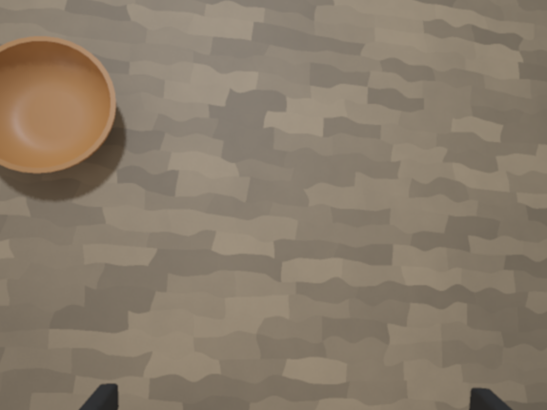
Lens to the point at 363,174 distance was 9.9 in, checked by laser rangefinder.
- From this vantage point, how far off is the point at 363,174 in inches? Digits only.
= 9.9
